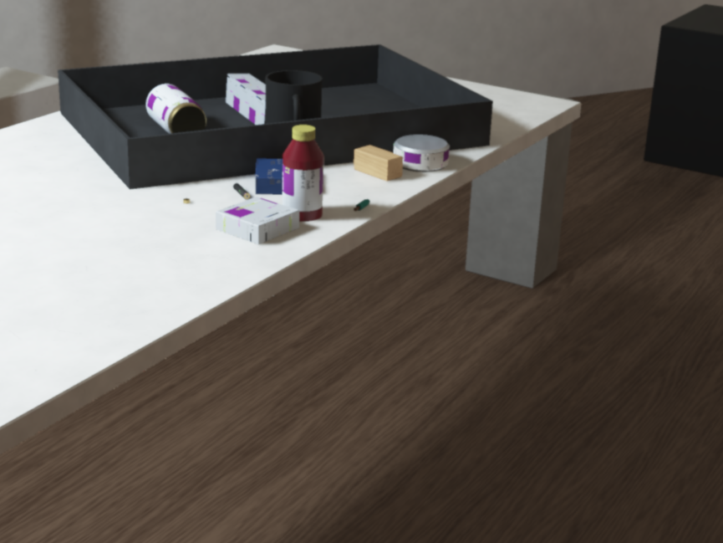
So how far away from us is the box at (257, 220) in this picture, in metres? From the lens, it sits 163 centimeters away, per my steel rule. The depth is 1.63m.
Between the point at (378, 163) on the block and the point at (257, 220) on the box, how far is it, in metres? I get 0.3m.
